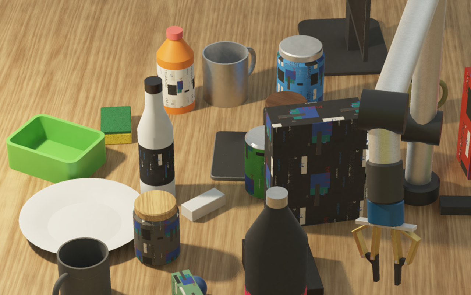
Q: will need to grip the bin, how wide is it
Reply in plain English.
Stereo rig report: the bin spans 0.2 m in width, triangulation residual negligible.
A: Based on your figure, 0.2 m.
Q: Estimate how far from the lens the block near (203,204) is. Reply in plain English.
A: 2.75 m from the camera.
